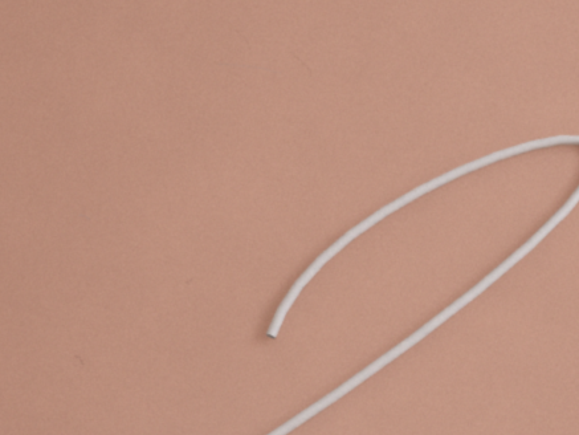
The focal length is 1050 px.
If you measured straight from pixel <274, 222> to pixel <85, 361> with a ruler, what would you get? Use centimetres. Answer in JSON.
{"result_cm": 7.1}
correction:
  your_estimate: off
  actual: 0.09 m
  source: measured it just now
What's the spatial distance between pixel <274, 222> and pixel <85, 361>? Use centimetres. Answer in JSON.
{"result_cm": 9}
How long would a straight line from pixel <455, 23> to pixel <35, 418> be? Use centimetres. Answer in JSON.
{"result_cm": 24}
